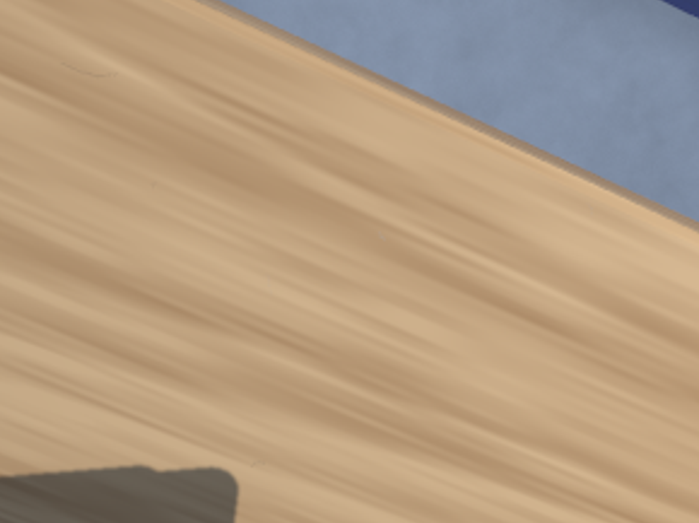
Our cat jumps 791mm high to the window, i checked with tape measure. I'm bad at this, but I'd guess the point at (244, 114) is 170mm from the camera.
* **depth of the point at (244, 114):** 144mm
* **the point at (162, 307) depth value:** 155mm
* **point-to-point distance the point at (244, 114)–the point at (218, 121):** 5mm
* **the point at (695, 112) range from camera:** 739mm
